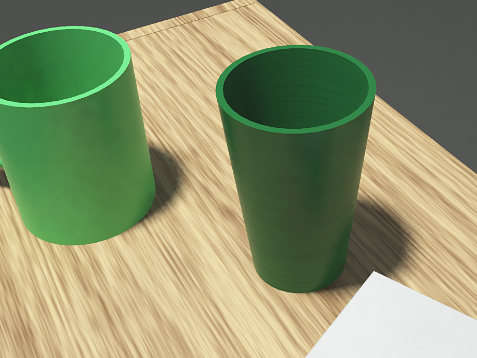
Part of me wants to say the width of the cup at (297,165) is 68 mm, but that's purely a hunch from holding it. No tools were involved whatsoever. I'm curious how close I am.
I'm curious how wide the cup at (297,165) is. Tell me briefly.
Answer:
I'd put it at 56 mm.
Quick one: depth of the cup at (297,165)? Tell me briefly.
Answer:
The camera is 279 mm from the cup at (297,165).
